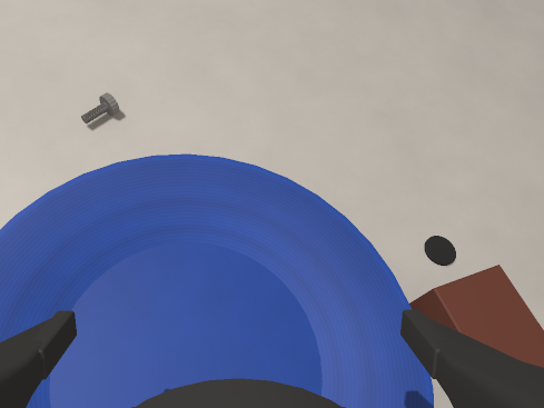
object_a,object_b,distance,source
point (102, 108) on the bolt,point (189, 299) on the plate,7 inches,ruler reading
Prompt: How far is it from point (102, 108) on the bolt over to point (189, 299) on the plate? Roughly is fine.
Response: It comes to 7 inches.

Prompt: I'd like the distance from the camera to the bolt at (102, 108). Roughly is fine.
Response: Depth: 14 inches.

